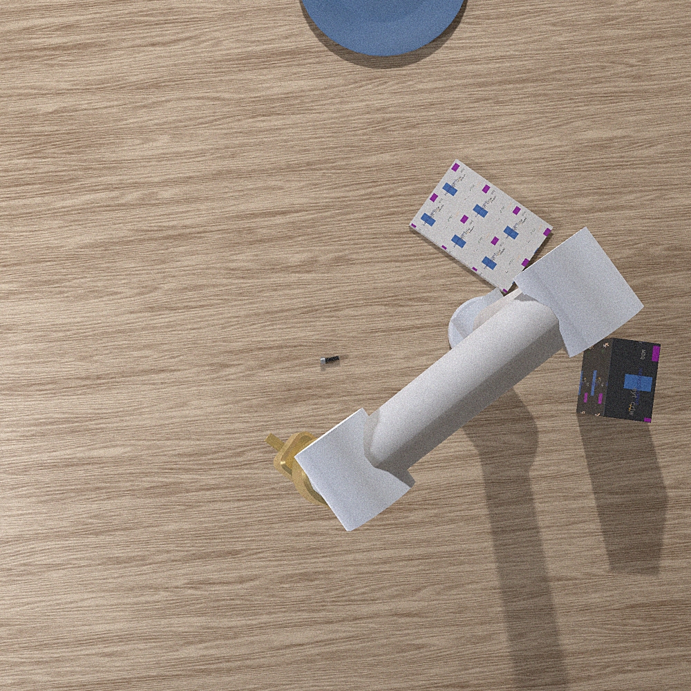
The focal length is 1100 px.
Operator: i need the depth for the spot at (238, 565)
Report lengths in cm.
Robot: It's roughly 163.7 cm from the lens.
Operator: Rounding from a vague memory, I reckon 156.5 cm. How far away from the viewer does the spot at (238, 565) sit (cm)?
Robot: The depth is 163.7 cm.
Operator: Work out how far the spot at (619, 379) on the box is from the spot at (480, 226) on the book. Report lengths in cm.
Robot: Around 32.9 cm, point to point.
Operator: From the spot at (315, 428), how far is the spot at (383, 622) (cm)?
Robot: I'd say 30.4 cm.
